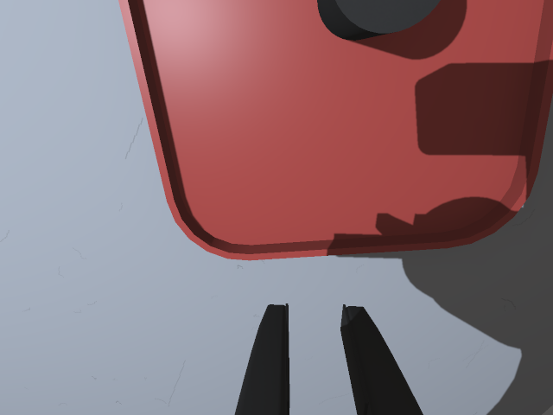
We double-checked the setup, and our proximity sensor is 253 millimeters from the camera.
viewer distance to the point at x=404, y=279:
255 millimeters
